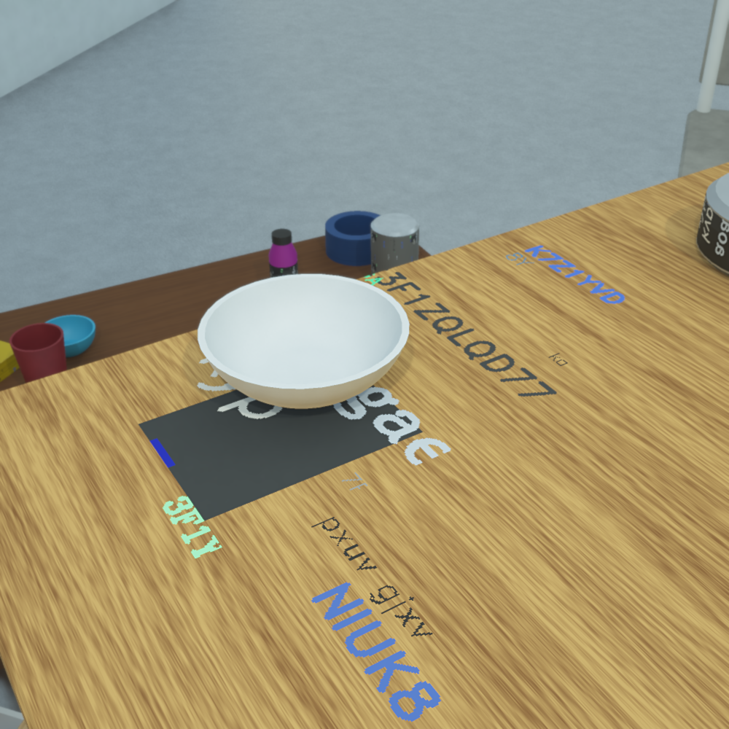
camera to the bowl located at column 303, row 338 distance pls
approx. 17.7 inches
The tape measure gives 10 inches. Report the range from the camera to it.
10 inches
